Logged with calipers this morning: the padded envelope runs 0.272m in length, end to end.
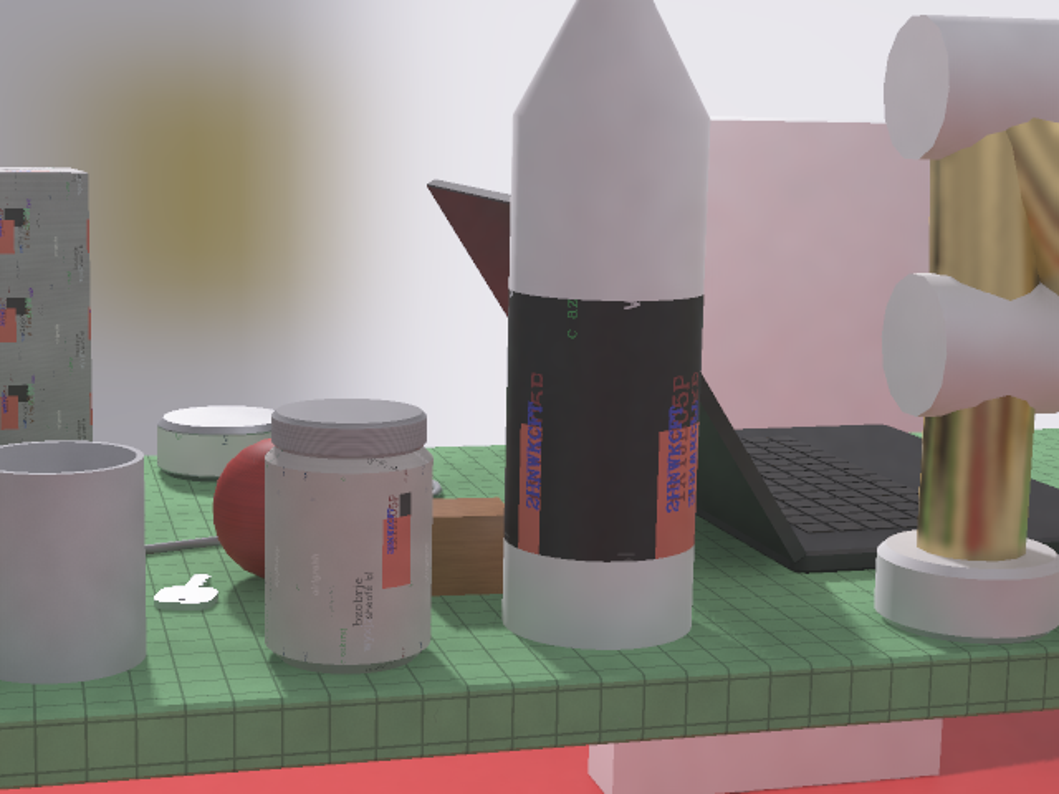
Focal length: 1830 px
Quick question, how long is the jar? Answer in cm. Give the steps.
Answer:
Depth ≈ 77.6 cm
Edges: (349, 399), (349, 674)
Size in pixels = 674 − 399 = 275 px
True size = depth × size in pixels / focal length = 77.6 × 275 / 1830 = 11.7 cm
